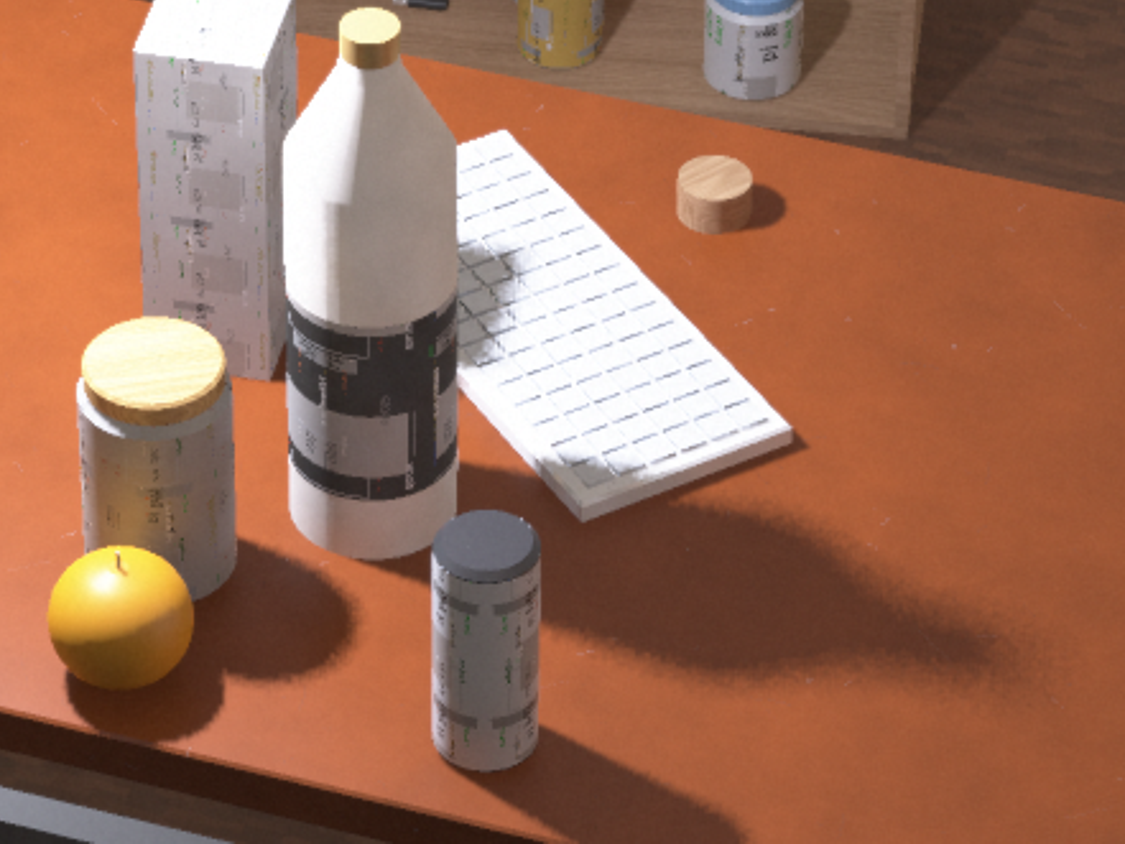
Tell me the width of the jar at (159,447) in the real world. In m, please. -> 0.08 metres
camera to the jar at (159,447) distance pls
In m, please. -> 2.98 metres
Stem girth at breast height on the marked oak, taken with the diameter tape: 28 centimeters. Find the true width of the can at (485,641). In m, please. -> 0.05 metres
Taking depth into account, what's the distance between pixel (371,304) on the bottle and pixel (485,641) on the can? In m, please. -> 0.19 metres
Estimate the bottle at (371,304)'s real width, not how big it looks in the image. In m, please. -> 0.09 metres
